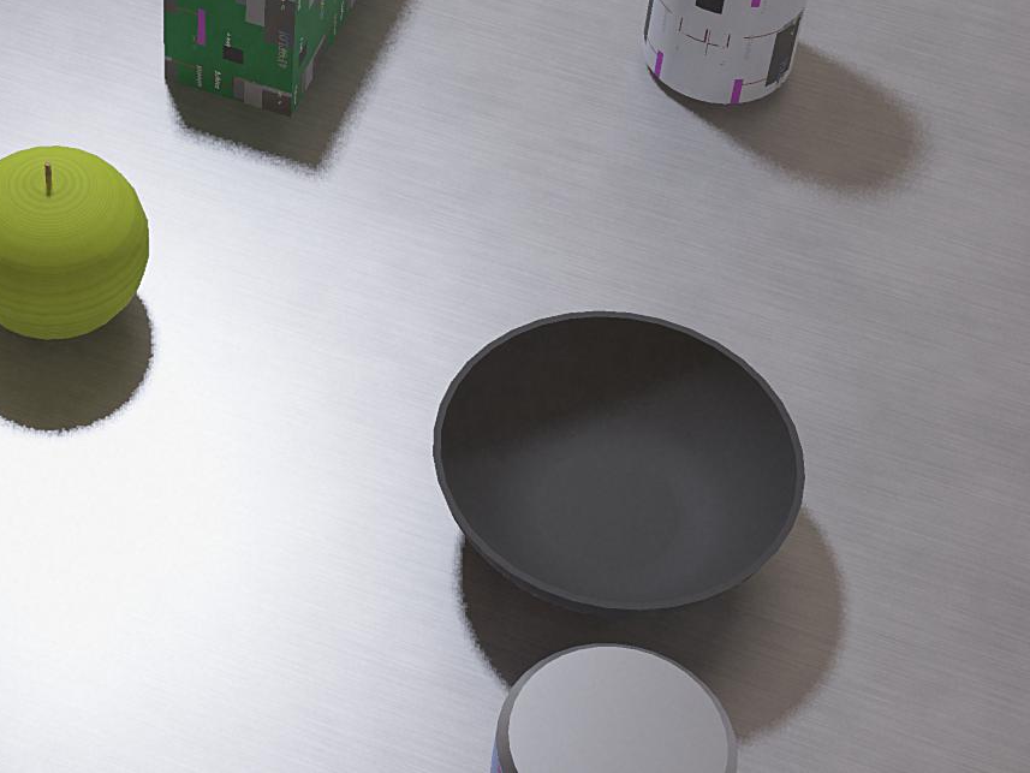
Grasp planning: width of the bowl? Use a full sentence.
The width of the bowl is 140 mm.

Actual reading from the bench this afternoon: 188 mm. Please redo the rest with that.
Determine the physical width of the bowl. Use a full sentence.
The bowl has a width of 188 mm.

